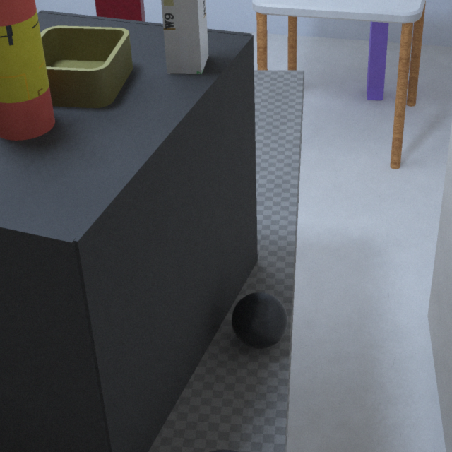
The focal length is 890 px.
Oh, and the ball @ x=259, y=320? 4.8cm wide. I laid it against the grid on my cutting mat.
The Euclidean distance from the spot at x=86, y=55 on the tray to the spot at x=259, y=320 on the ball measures 26.7cm.
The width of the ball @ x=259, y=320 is 4.8cm.
